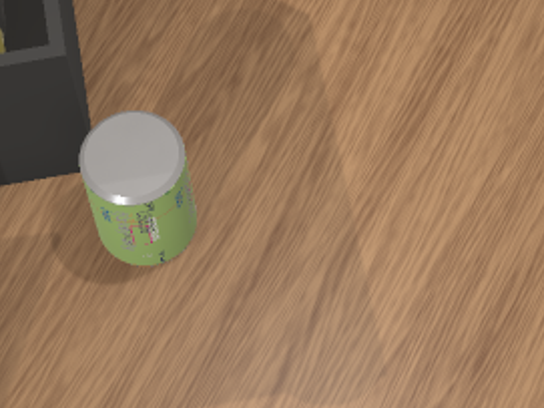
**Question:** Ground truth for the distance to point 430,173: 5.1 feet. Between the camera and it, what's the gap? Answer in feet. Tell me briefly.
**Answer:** The range from the camera to point 430,173 is 5.1 feet.

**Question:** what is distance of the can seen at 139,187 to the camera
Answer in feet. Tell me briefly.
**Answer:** Relative to the camera, the can seen at 139,187 sits at a depth of 4.7 feet.

